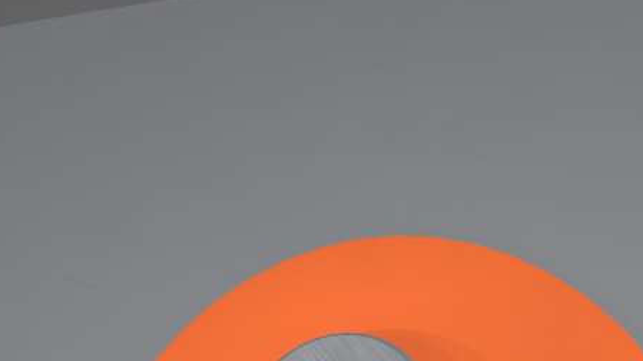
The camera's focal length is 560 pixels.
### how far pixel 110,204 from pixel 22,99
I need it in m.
0.248 meters

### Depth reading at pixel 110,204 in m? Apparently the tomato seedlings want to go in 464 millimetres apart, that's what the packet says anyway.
0.45 meters

